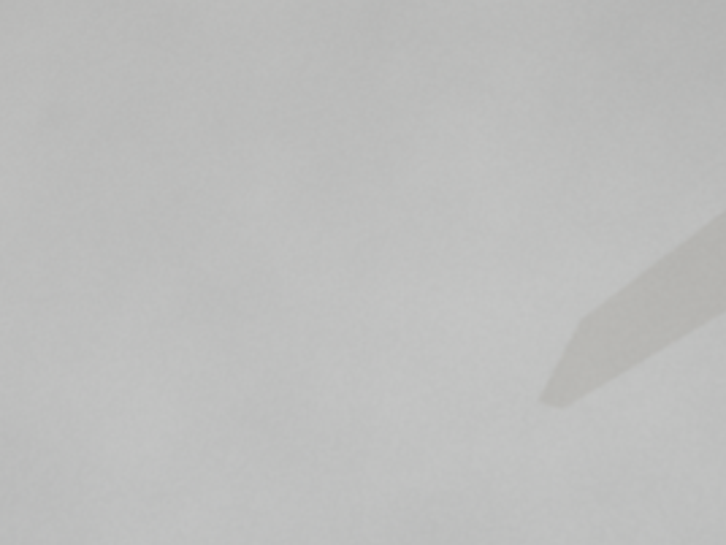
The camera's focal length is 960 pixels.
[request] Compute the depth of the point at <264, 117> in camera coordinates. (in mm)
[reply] The range from the camera to the point at <264, 117> is 149 millimeters.
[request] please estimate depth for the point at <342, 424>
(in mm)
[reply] The depth of the point at <342, 424> is 129 millimeters.
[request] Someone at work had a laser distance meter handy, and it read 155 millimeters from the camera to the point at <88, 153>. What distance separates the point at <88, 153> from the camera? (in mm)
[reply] In camera coordinates, the point at <88, 153> has a depth of 155 millimeters.
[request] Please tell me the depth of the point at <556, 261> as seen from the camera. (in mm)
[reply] The z-distance from the camera to the point at <556, 261> is 129 millimeters.
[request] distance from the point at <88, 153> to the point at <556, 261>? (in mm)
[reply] In the real scene, the point at <88, 153> and the point at <556, 261> are separated by 74 millimeters, point to point.
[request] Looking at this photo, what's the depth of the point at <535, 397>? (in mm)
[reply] In camera coordinates, the point at <535, 397> has a depth of 123 millimeters.
